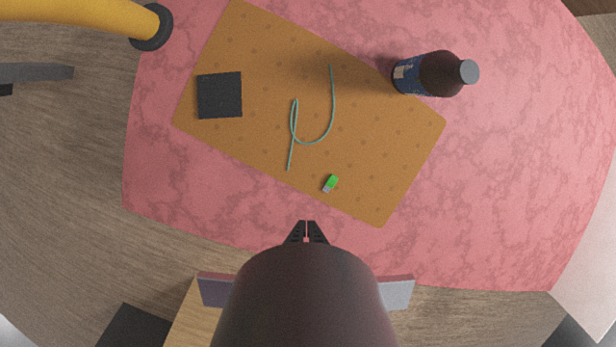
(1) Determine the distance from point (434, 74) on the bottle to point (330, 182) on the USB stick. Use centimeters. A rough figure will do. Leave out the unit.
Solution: 25
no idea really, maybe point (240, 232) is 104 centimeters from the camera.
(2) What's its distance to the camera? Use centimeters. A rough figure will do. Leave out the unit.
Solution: 49
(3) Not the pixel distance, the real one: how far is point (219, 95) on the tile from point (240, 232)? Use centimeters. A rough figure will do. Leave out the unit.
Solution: 26
